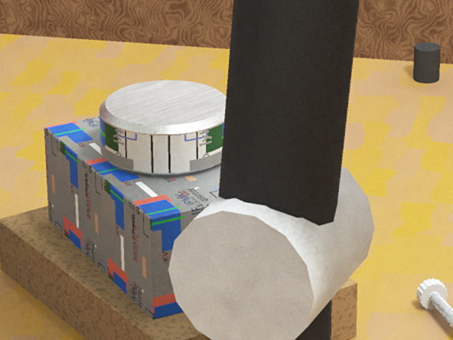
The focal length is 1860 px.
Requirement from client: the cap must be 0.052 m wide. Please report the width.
around 0.021 m
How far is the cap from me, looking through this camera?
around 1.576 m
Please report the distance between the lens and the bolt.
around 1.203 m
